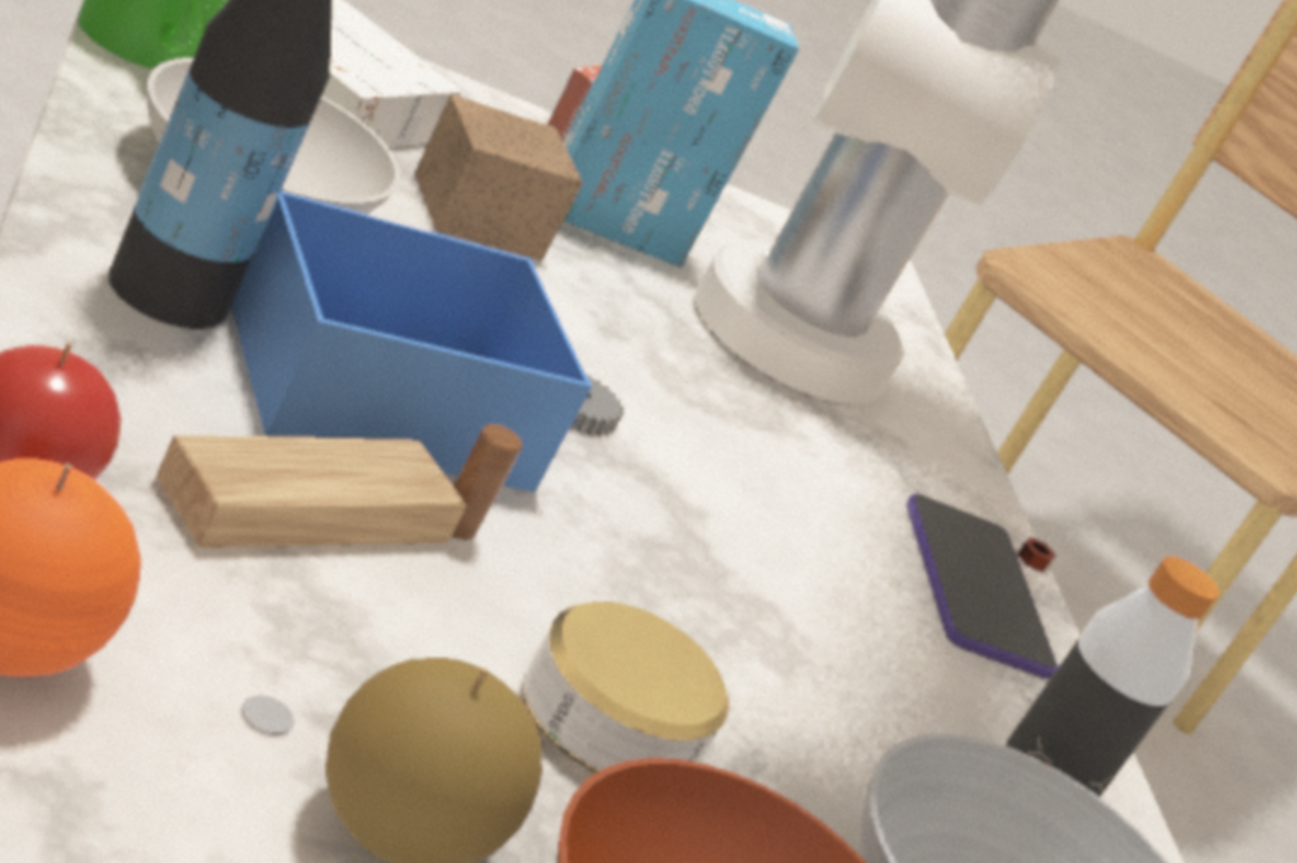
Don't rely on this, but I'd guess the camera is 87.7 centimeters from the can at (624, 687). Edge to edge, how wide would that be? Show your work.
Distance from the camera ≈ 85.6 cm
Edges: (538, 645), (712, 742)
Apparent size = √((712 − 538)² + (742 − 645)²) = 199 px
Focal length ≈ 2050 px
Real size = distance from the camera × apparent size ÷ focal length = 85.6 × 199 ÷ 2050 = 8.3 cm
